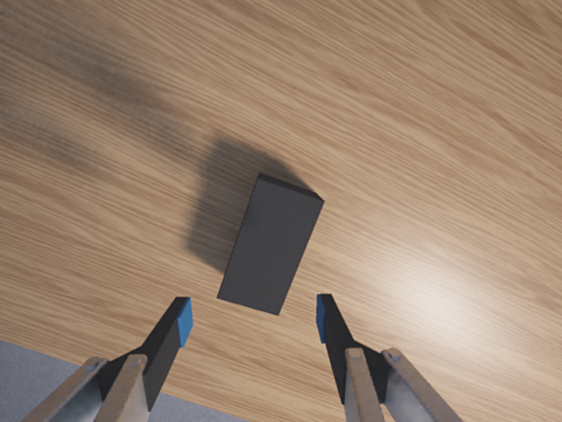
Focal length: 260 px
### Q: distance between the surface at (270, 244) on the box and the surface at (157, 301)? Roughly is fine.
I get 13 centimetres.

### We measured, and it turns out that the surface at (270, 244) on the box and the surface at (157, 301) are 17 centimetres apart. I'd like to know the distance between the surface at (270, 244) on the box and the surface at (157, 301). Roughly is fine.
17 centimetres, going by the figure you gave.

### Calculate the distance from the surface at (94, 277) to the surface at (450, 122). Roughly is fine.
I get 43 centimetres.

